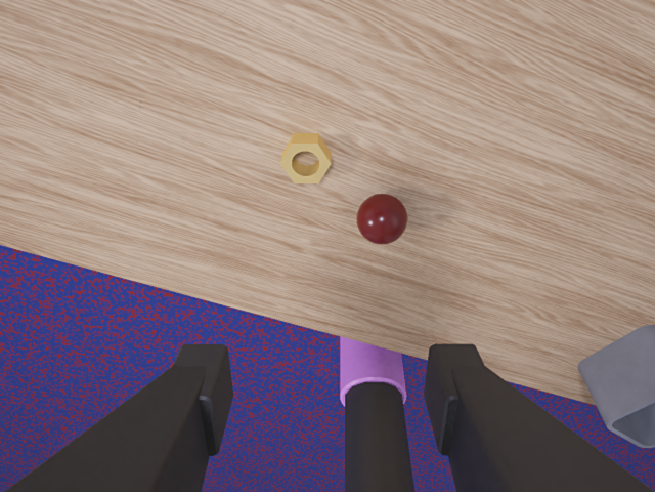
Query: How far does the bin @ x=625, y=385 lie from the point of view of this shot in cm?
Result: 51.8 cm
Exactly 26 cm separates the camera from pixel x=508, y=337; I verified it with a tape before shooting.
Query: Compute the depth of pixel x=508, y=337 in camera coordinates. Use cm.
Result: 26 cm
